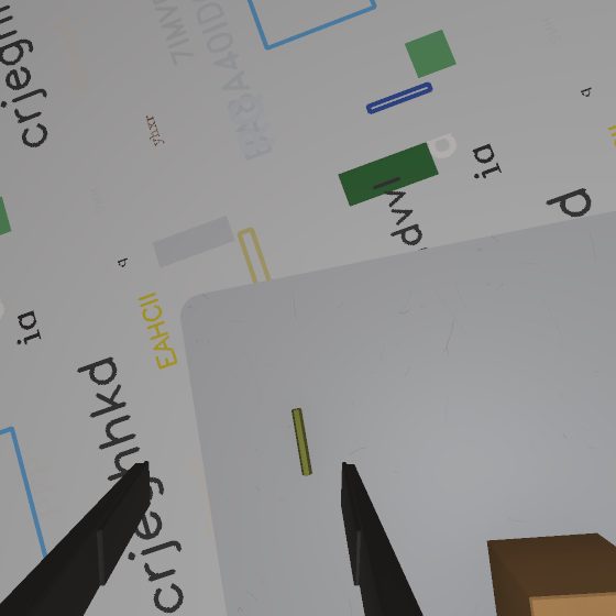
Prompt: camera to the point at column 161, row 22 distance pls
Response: around 0.281 m

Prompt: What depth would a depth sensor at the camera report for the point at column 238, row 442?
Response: around 0.253 m

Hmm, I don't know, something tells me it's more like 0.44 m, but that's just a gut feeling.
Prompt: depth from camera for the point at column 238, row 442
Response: around 0.253 m

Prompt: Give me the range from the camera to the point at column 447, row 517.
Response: around 0.241 m

